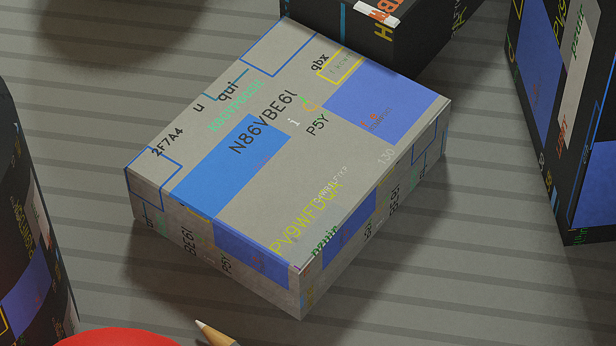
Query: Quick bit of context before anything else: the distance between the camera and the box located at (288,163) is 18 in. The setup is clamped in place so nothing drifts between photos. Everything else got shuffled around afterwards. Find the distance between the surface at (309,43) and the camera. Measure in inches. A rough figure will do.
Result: 20 in.
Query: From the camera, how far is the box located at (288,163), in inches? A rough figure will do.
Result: 18 in.
